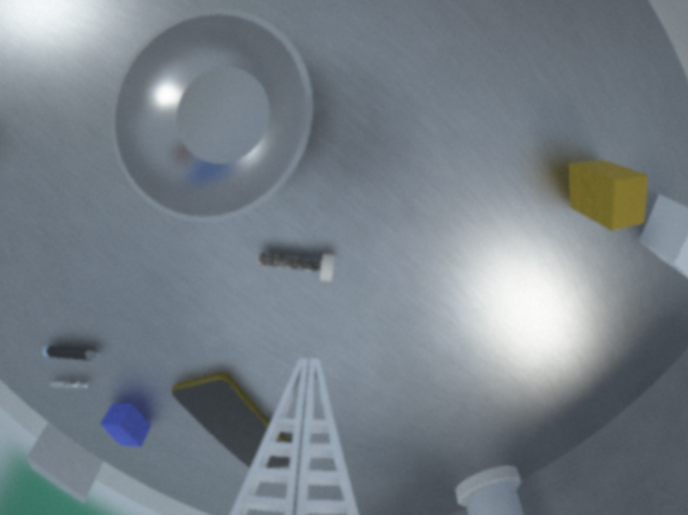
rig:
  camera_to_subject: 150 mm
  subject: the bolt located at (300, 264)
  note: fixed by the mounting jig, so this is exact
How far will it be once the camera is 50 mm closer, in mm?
100 mm.
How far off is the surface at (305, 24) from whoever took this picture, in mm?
Approx. 113 mm.
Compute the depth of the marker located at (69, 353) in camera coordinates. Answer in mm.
Approx. 179 mm.
